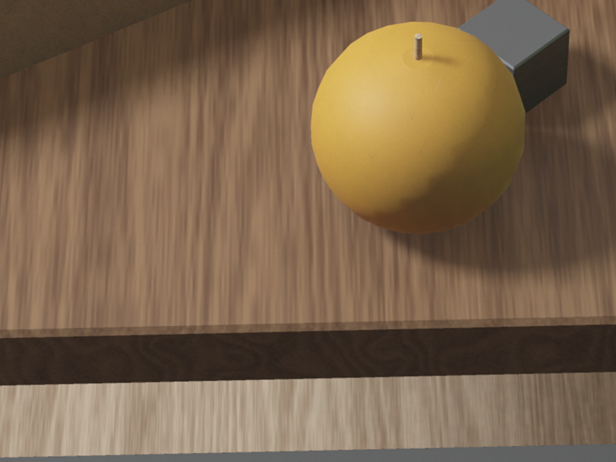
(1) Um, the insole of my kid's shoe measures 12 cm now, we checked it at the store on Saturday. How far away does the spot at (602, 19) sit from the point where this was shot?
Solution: approximately 106.2 cm
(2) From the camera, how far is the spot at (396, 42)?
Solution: approximately 96.3 cm
